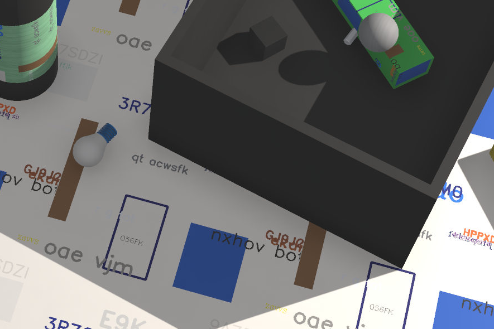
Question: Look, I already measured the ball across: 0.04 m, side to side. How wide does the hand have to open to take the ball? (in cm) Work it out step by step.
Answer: True size = 4.0 cm (given)
So the width is 4.0 cm.
